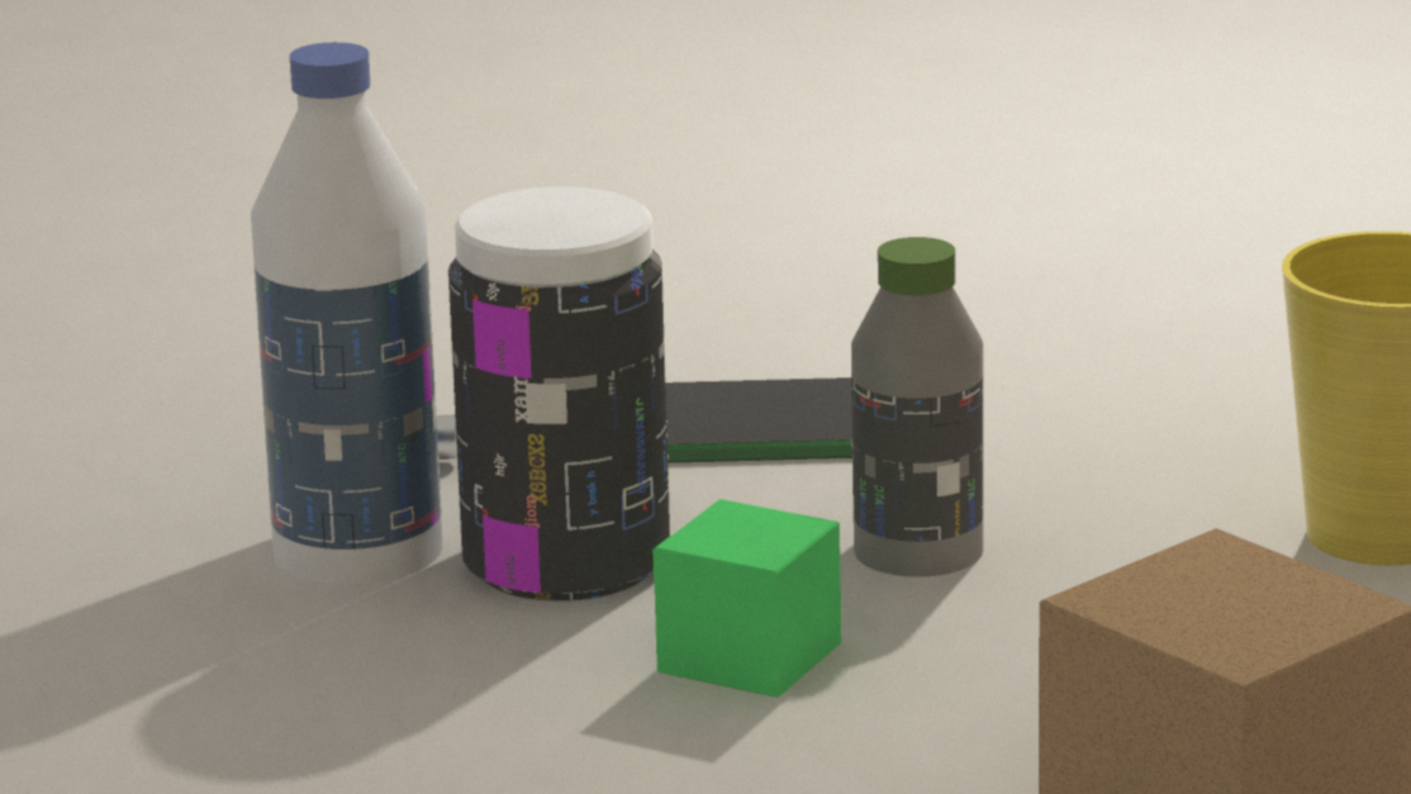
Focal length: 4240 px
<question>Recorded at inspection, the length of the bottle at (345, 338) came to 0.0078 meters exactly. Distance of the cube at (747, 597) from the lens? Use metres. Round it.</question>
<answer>1.5 meters</answer>
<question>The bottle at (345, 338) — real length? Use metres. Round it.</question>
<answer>Roughly 0.2 meters. The 0.0078 meters figure must have the wrong number or unit.</answer>
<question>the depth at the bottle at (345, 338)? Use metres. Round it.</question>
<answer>1.6 meters</answer>
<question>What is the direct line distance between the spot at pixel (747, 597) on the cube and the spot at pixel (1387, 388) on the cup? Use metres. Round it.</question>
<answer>0.3 meters</answer>
